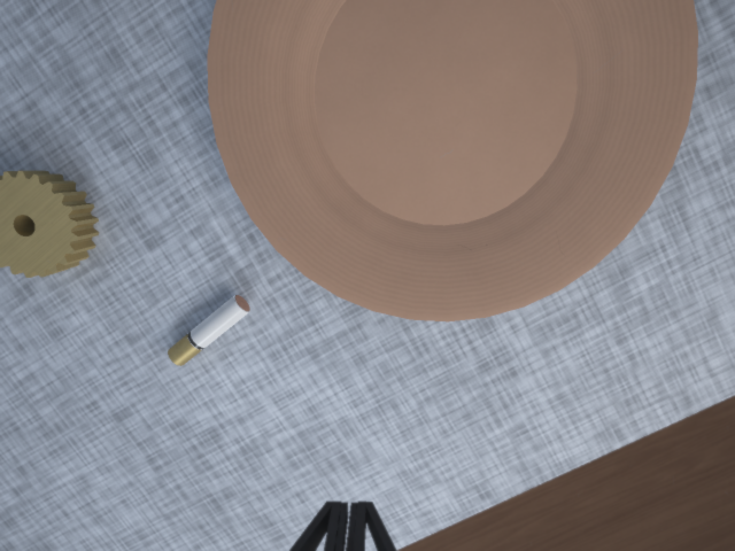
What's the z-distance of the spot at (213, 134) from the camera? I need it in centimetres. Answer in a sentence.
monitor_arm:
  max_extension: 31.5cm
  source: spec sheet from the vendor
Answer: The distance between the lens and the spot at (213, 134) is 20.4 cm.
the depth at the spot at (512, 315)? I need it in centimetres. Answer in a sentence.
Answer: Relative to the camera, the spot at (512, 315) sits at a depth of 21.9 cm.
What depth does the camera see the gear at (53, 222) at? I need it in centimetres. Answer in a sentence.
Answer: Relative to the camera, the gear at (53, 222) sits at a depth of 19.9 cm.
